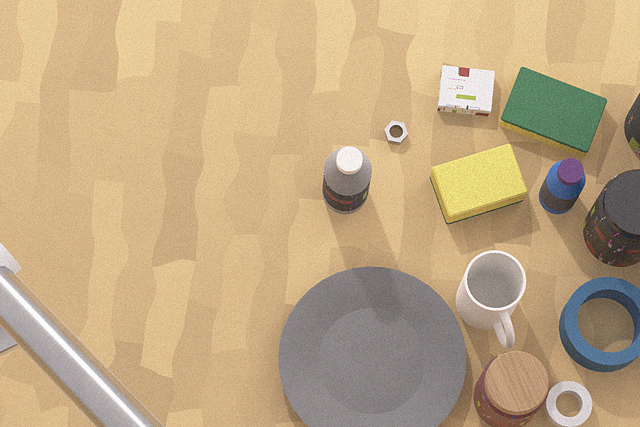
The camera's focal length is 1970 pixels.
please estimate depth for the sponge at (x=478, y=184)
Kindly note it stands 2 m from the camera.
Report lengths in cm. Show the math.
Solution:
Distance from the camera = 200.0 cm, as given
No estimate is needed, so the answer is 200.0 cm.
